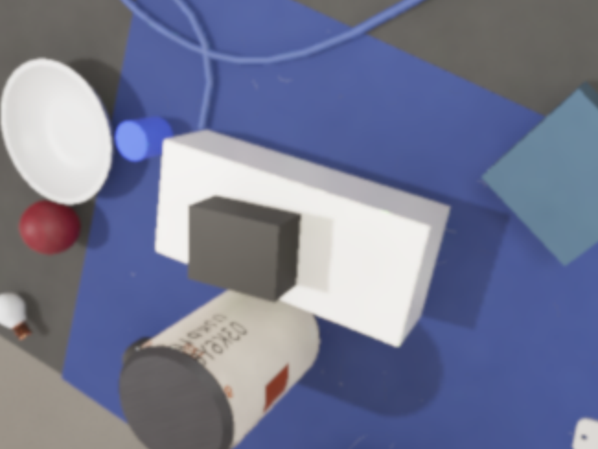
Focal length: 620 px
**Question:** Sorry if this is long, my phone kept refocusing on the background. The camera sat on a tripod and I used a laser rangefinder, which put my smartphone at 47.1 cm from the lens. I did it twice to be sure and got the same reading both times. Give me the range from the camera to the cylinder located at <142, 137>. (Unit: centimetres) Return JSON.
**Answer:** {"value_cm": 39.4}

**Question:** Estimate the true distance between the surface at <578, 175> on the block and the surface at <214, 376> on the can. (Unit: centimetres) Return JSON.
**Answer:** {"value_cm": 19.7}

